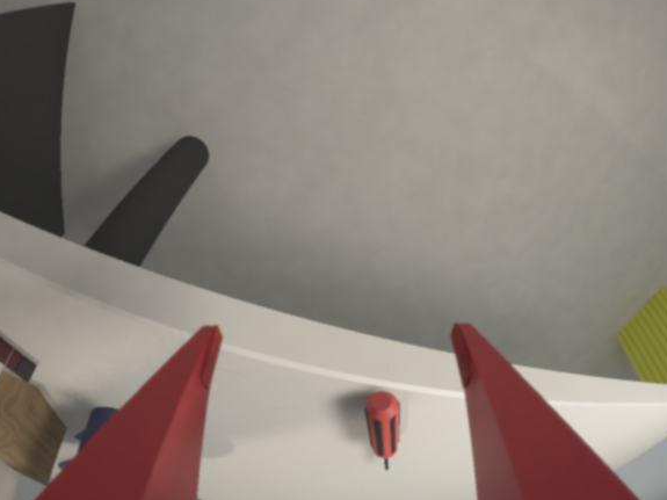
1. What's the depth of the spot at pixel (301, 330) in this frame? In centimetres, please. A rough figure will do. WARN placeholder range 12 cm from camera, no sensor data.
16
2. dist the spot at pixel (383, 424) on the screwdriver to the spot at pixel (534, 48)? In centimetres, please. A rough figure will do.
79
